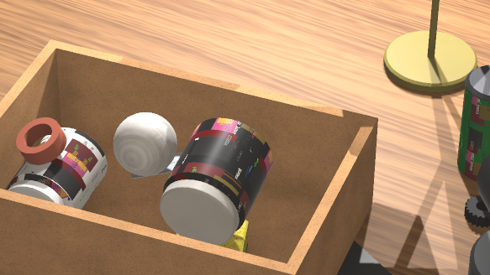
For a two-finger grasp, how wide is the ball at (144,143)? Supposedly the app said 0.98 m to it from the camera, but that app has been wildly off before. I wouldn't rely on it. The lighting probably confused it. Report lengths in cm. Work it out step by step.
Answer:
Depth ≈ 190.9 cm
Opposite edges: (113, 144), (176, 144)
Size in the image = 176 − 113 = 63 px
Focal length ≈ 1850 px
Real size = depth × size in the image / focal length = 190.9 × 63 / 1850 = 6.5 cm
